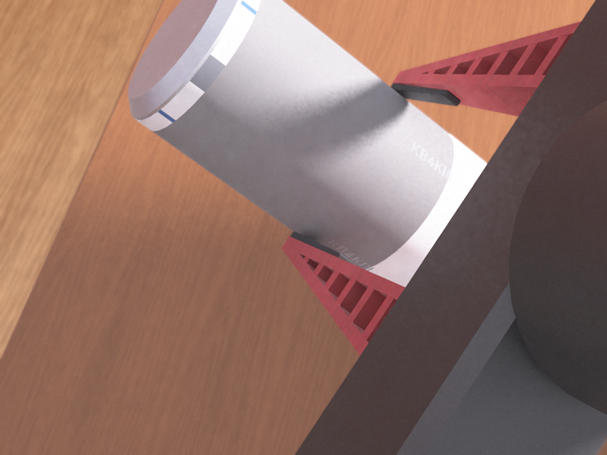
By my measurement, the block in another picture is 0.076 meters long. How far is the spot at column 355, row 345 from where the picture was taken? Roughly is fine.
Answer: 0.3 meters.
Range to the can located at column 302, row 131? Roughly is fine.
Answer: 0.35 meters.
